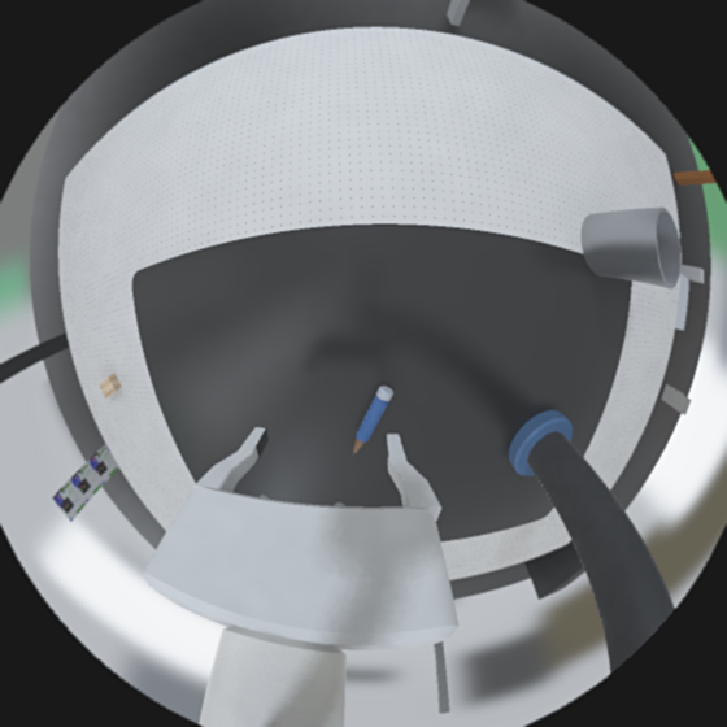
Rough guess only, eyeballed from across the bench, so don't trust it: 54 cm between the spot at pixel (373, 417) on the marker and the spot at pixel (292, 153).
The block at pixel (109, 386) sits 22.4 cm from the camera.
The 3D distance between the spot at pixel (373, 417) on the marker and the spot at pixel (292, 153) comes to 24.7 cm.
